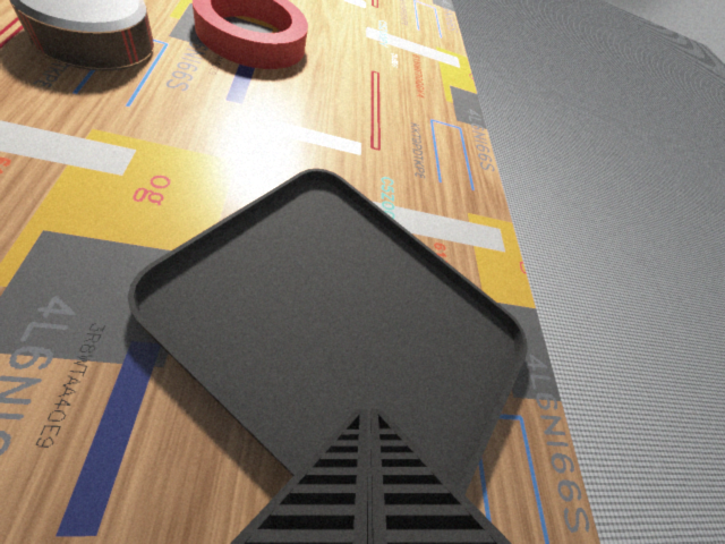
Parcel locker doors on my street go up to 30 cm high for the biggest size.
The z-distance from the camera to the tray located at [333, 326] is 21 cm.
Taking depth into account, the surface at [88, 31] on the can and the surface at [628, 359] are 152.1 cm apart.
